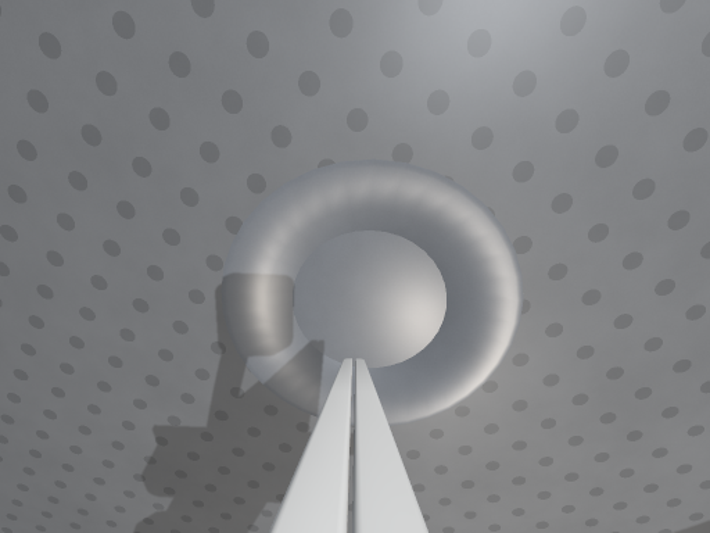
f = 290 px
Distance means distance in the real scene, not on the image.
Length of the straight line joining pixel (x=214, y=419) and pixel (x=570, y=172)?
258 mm
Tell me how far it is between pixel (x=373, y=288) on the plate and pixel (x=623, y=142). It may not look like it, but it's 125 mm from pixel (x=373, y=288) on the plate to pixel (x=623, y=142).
125 mm
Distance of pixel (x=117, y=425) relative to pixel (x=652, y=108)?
344 mm
